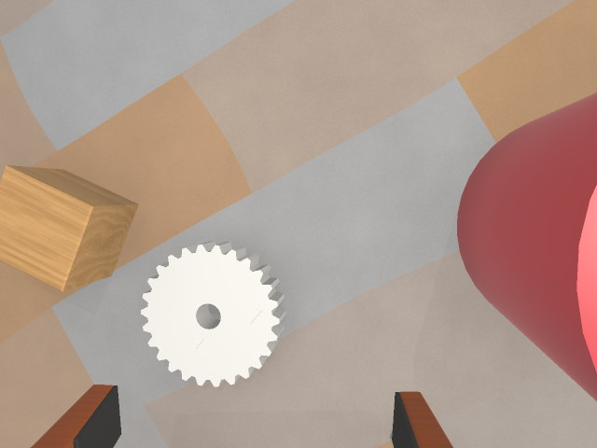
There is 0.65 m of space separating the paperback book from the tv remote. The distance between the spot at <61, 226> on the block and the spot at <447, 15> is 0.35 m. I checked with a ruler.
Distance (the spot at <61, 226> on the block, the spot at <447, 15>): 0.35 m.
